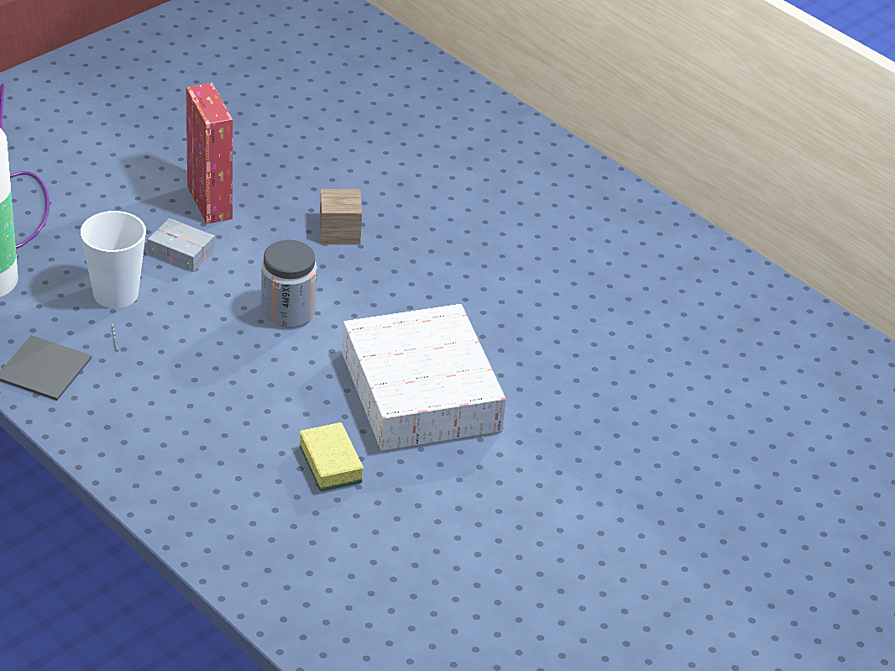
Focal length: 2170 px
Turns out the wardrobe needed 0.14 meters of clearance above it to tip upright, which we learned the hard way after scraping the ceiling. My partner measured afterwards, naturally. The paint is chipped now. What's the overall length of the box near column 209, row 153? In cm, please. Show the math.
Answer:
Depth ≈ 305.1 cm
Edge pixels: (208, 83), (210, 222)
Span in the image = √((210 - 208)² + (222 - 83)²) = 139 px
Physical span = depth · span in the image / focal length = 305.1 · 139 / 2170 = 19.5 cm
